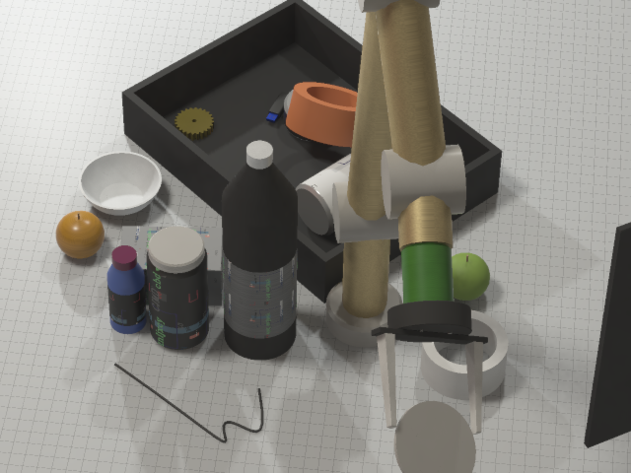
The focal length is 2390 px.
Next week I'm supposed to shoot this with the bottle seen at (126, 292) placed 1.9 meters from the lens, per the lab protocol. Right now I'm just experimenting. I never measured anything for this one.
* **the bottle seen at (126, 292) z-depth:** 2.86 meters
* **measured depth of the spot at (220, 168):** 3.01 meters
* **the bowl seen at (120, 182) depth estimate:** 3.09 meters
